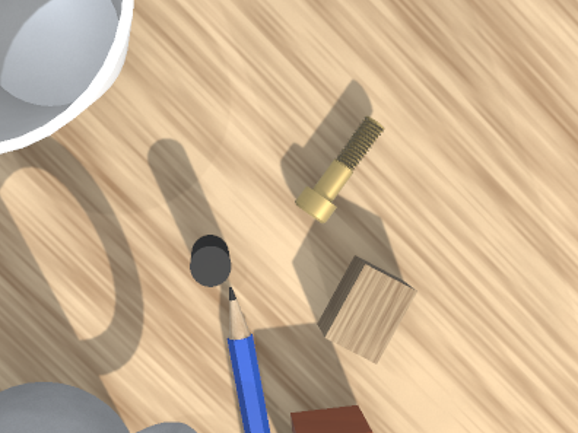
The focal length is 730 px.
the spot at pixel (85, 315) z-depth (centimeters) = 30.6
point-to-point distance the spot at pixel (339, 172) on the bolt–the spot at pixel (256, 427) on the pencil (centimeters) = 11.3
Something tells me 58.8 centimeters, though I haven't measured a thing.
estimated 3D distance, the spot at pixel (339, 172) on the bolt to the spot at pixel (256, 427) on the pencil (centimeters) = 11.3
